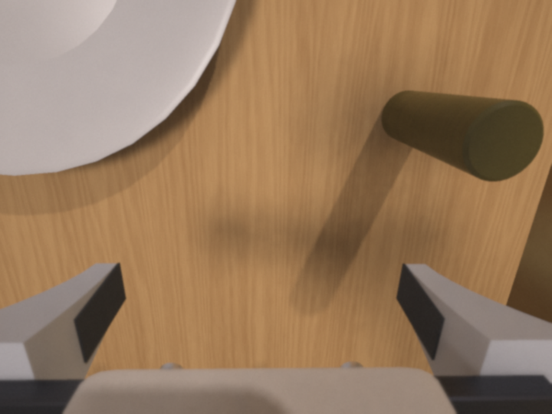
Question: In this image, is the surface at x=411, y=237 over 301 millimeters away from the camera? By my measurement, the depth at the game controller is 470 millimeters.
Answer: no

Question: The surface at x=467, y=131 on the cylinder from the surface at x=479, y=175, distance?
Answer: The direct distance between the surface at x=467, y=131 on the cylinder and the surface at x=479, y=175 works out to 15 millimeters.

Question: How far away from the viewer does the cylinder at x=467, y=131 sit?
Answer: The cylinder at x=467, y=131 sits 104 millimeters from the camera.

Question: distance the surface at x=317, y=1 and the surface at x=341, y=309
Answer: The surface at x=317, y=1 and the surface at x=341, y=309 are 176 millimeters apart.

